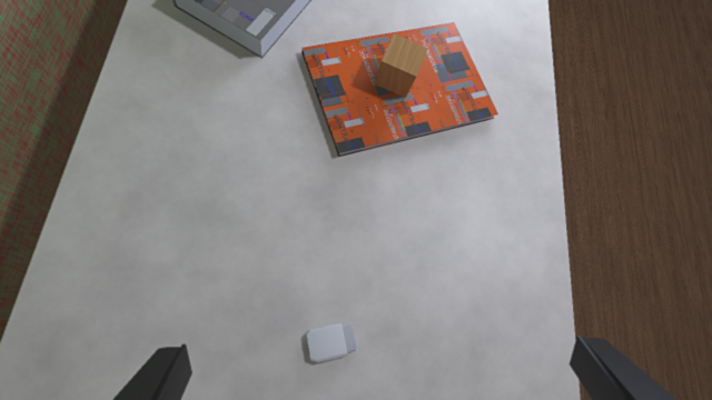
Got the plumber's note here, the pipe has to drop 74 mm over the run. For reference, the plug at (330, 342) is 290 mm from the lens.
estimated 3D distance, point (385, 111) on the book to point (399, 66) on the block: 41 mm
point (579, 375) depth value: 84 mm
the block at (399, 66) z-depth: 337 mm
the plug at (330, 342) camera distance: 290 mm
